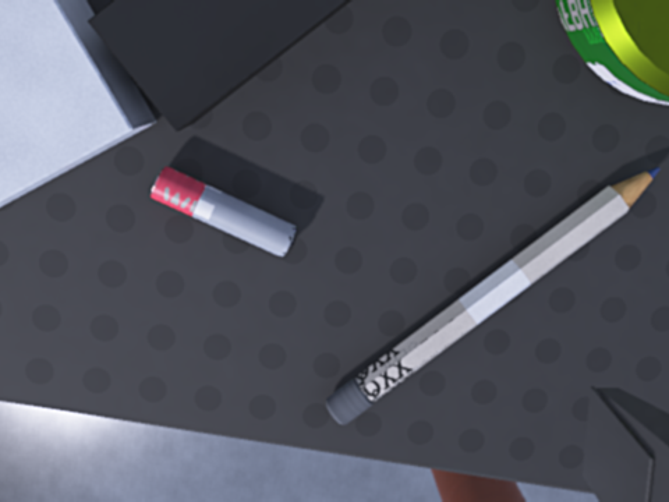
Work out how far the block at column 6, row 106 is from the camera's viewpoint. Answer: About 7.9 inches.
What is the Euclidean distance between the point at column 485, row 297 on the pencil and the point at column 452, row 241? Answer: About 0.8 inches.
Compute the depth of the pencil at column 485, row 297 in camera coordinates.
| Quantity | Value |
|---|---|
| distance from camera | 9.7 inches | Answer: 9.7 inches.
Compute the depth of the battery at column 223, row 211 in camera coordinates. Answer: About 9.3 inches.
